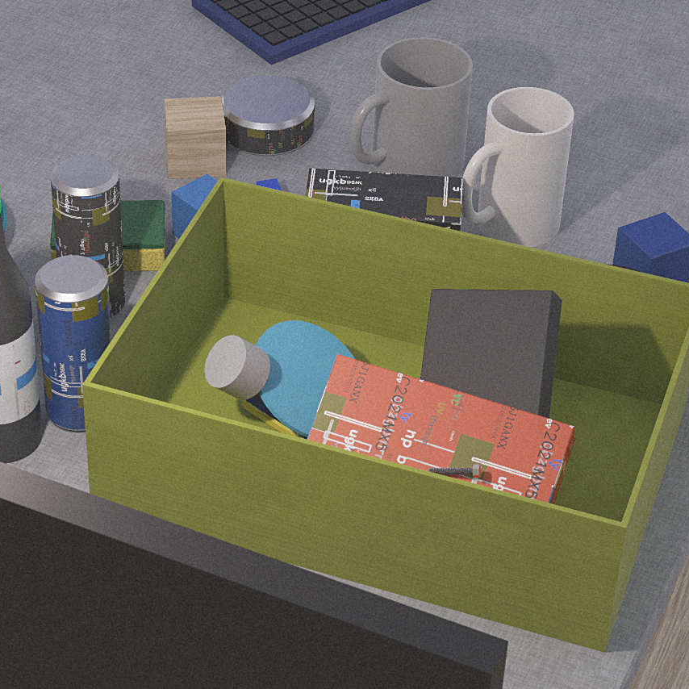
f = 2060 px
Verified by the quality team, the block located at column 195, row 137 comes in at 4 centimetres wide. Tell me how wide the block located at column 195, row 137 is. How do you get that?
Real size ≈ 4.0 cm (given)
There's nothing to calculate: the width is 4.0 cm.
